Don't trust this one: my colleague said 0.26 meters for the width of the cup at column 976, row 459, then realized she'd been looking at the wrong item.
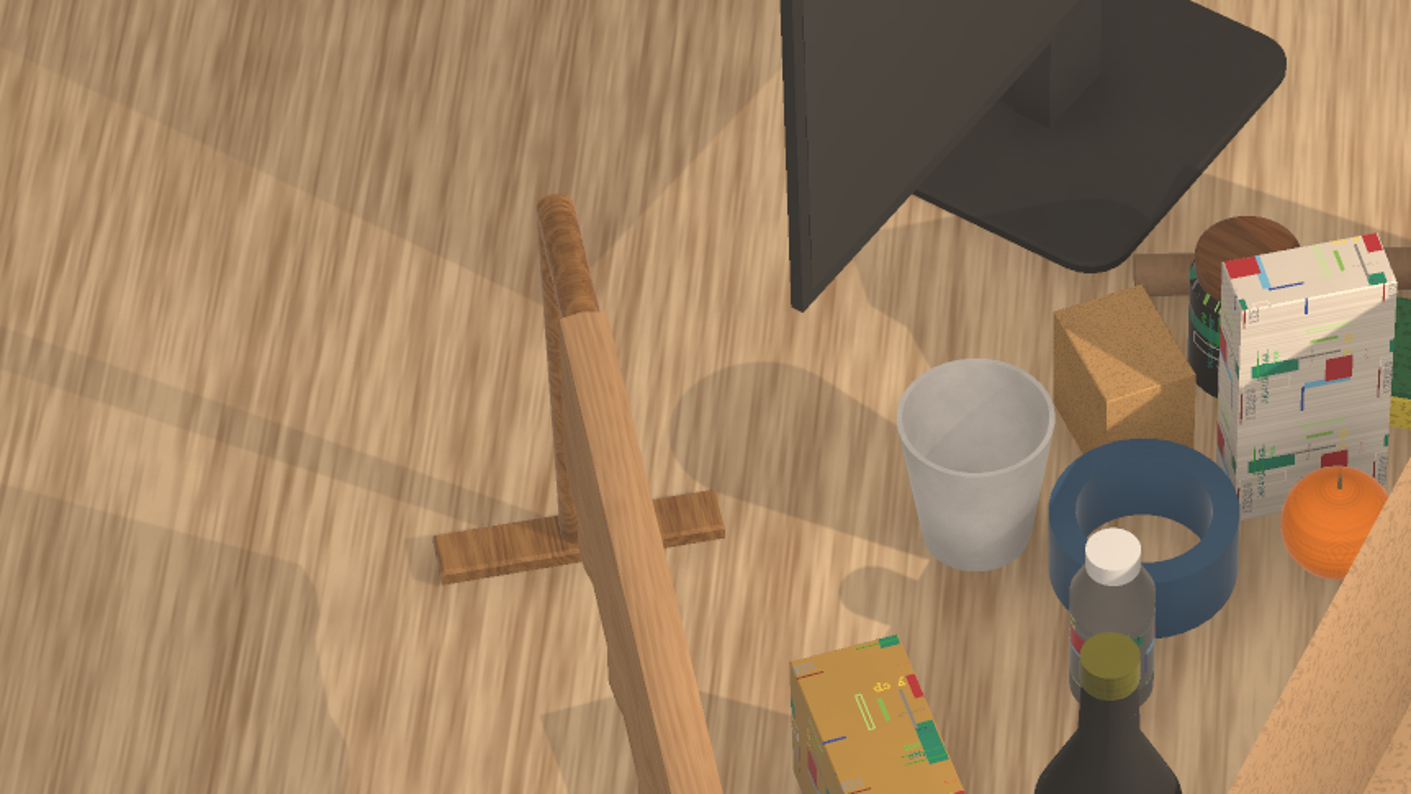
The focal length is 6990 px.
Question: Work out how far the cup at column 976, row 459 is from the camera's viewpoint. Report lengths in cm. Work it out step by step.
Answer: Actual span ≈ 7.5 cm
Endpoints: (907, 464), (1045, 464)
Apparent span = 1045 − 907 = 138 px
Distance = focal length × actual span / apparent span = 6990 × 7.5 / 138 = 379.9 cm
